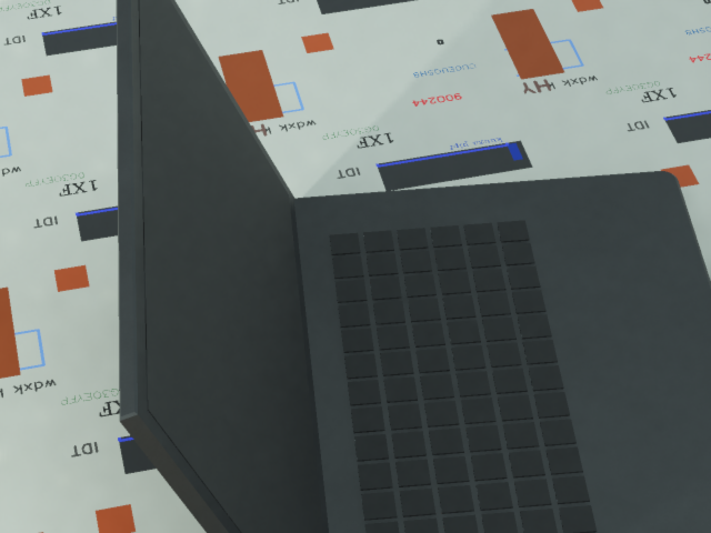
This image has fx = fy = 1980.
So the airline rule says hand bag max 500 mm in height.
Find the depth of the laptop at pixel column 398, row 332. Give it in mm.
1055 mm.
